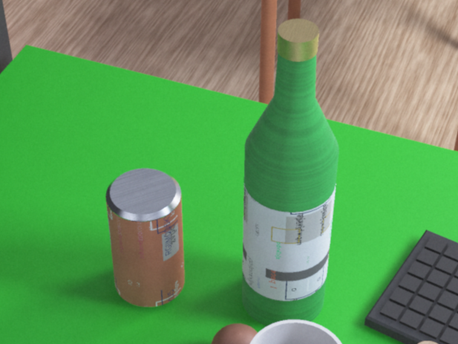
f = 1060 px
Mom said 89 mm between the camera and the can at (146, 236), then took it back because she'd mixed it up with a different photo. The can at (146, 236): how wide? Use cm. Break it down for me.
Distance from the camera: about 93.5 cm
Endpoints: (110, 240), (182, 235)
Size in pixels = sqrt((182 - 110)^2 + (240 - 235)^2) = 72 px
True size = distance from the camera * size in pixels / focal length = 93.5 * 72 / 1060 = 6.4 cm
